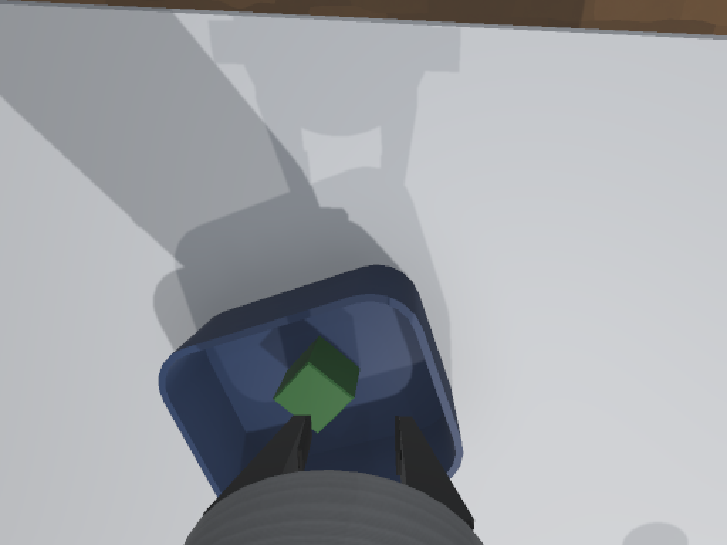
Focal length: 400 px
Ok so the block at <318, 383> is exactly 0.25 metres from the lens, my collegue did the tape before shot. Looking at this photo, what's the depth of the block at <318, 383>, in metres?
That's 0.25 metres.
